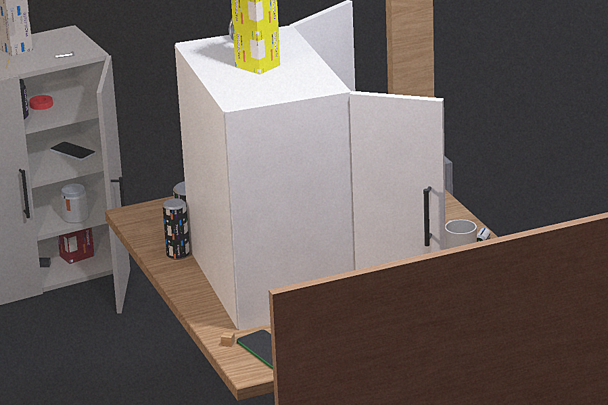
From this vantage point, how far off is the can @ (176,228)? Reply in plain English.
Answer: About 15.5 ft from the camera.
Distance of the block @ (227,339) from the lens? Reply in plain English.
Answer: 14.4 ft or so.
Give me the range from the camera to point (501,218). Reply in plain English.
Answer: It's about 22.4 ft away.
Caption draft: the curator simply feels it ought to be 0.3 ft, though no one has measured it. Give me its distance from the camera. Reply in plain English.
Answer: About 22.4 ft from the camera.
